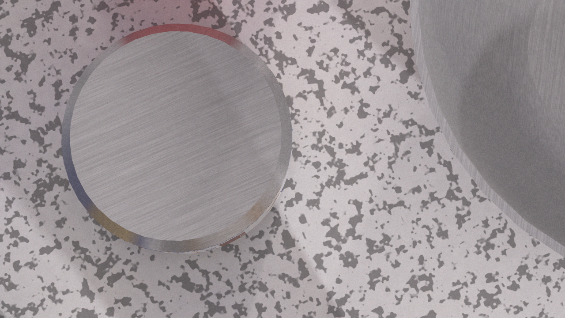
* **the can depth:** 33 cm
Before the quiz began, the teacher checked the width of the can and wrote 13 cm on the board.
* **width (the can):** 13 cm
